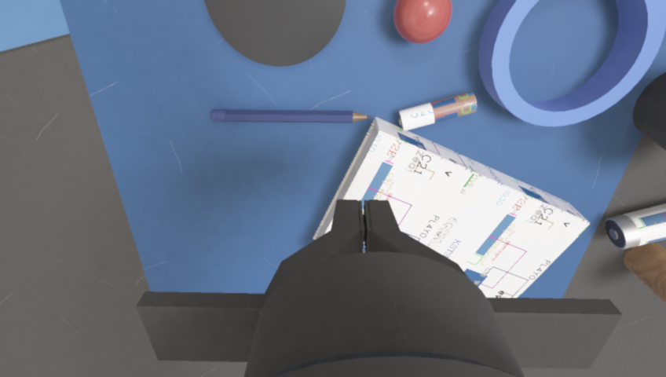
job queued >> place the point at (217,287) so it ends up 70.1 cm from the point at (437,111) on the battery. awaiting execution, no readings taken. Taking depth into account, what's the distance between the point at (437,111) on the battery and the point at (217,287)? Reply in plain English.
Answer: About 25.6 cm.
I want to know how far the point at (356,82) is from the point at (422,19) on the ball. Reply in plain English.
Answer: Somewhere around 6.2 cm.
